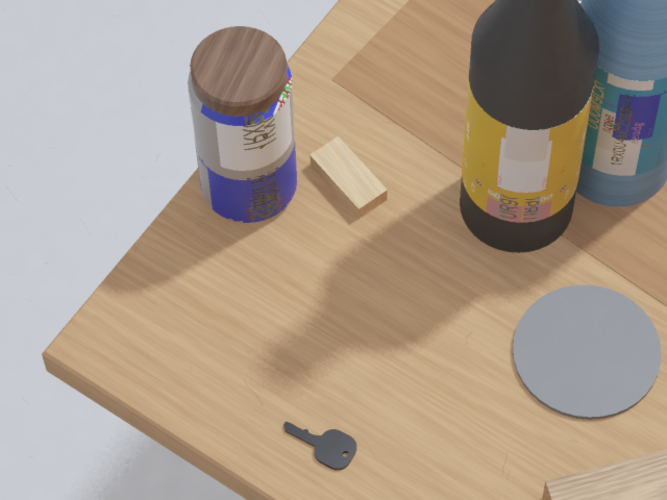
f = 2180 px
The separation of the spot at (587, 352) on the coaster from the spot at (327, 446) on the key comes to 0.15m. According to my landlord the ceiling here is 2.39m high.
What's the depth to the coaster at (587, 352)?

It's 1.18m away.

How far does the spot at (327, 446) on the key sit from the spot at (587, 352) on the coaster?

I get 0.15m.

